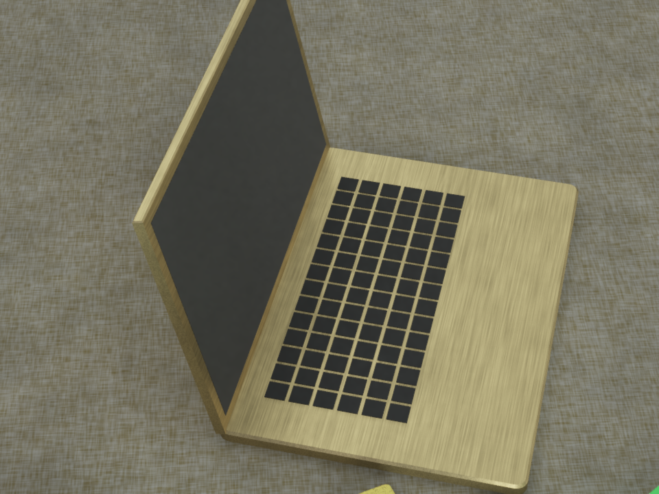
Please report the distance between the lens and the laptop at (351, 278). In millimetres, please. The laptop at (351, 278) is at a depth of 1246 mm.
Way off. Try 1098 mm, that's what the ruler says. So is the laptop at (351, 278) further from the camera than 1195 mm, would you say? No.
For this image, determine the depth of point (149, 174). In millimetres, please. The camera sees point (149, 174) at a depth of 1197 mm.
